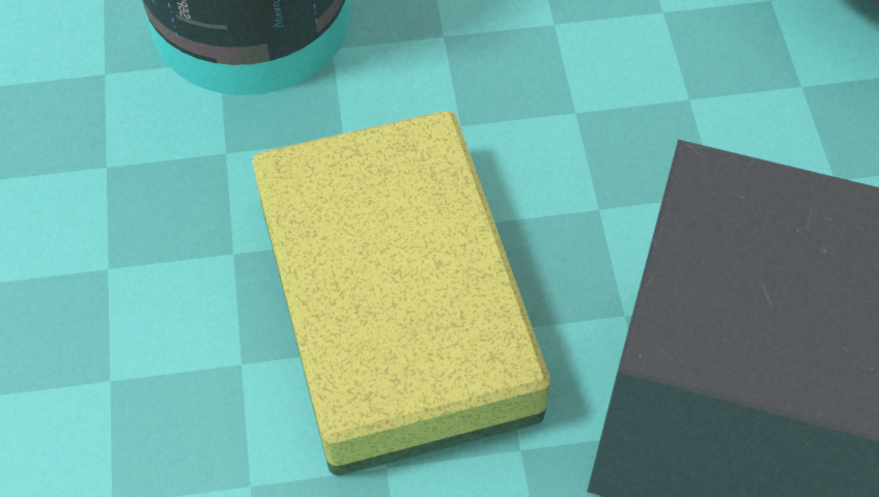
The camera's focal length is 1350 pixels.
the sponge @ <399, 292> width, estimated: 6 centimeters.
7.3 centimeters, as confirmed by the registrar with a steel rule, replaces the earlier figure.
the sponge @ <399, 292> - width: 7.3 centimeters.
